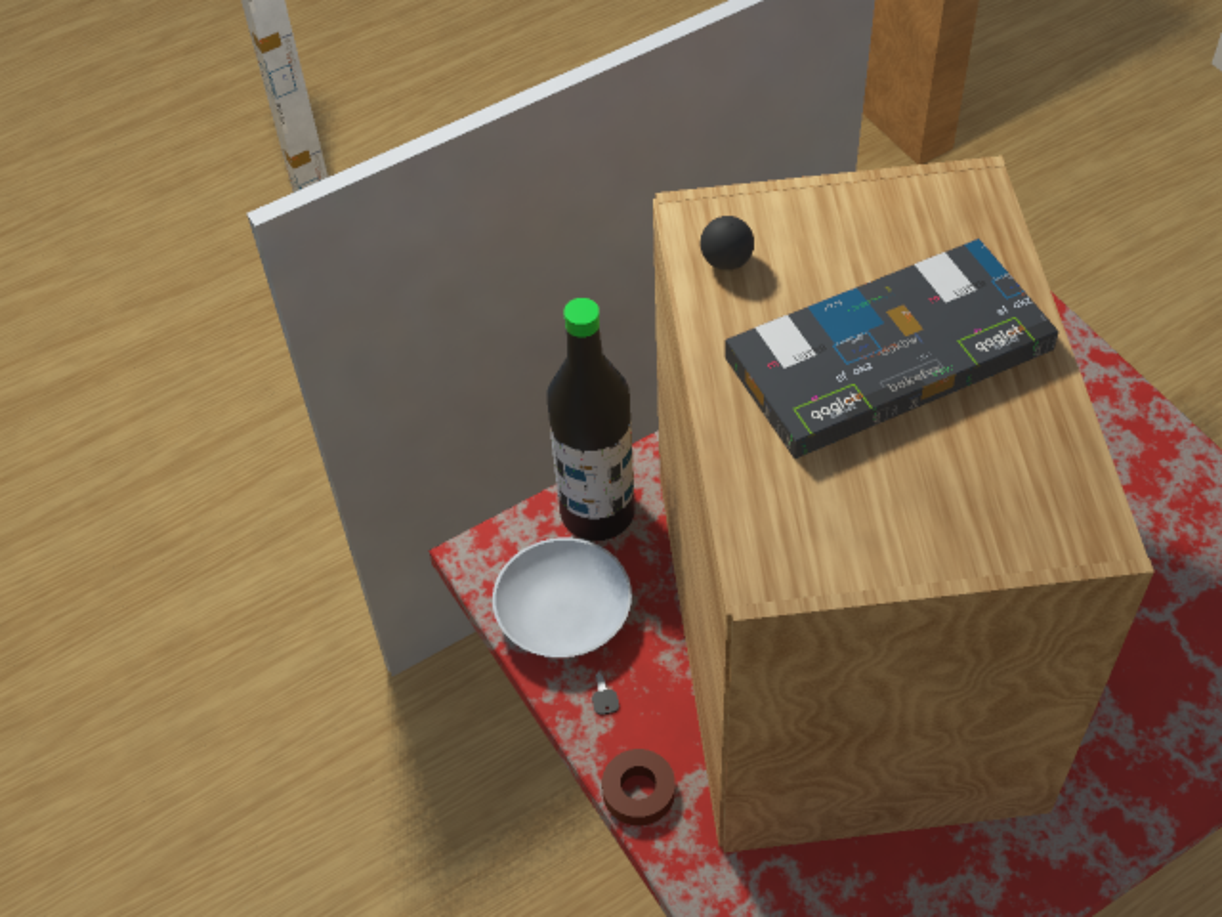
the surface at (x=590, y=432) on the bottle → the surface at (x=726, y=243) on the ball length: 28 centimetres
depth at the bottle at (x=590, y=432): 148 centimetres
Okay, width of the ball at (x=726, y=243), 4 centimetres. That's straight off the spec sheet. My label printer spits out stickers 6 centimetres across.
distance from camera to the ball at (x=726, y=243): 127 centimetres
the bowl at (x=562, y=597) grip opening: 12 centimetres
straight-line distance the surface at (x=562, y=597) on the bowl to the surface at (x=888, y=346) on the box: 50 centimetres
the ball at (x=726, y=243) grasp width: 4 centimetres
